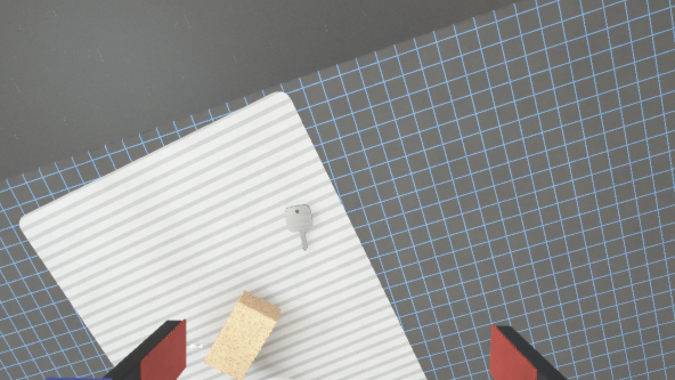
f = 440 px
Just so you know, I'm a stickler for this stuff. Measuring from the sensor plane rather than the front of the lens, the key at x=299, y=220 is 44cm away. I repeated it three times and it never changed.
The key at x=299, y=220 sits 44cm from the camera.
